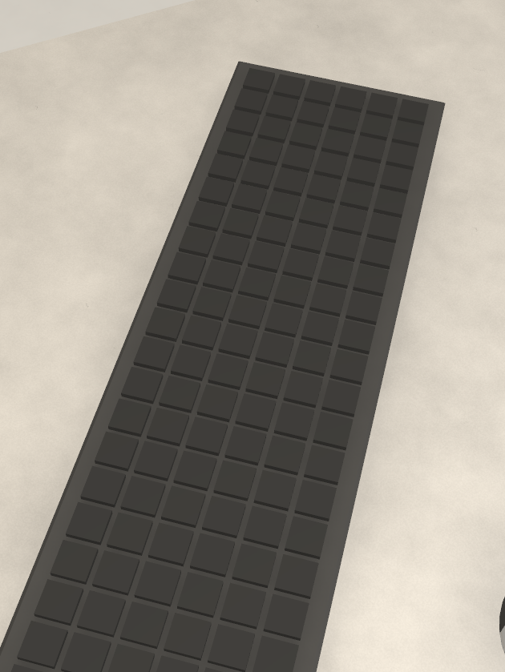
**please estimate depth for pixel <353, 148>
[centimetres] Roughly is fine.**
61

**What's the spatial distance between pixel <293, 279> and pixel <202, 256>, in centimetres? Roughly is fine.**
5

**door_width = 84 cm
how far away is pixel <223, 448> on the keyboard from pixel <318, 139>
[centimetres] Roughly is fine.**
21

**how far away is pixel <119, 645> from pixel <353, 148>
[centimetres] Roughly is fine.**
32

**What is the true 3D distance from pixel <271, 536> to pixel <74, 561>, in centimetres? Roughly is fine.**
9

